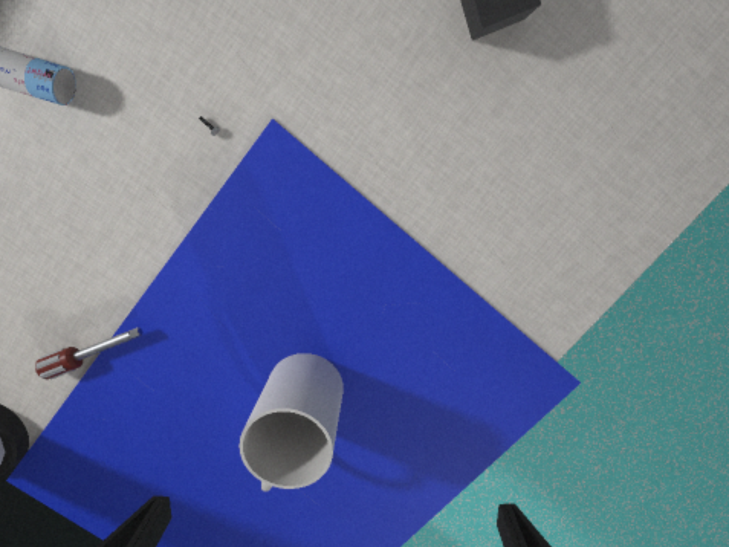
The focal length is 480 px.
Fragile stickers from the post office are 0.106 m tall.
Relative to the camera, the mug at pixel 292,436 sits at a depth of 0.489 m.
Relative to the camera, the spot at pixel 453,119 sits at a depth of 0.442 m.
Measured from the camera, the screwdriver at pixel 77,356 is 0.497 m away.
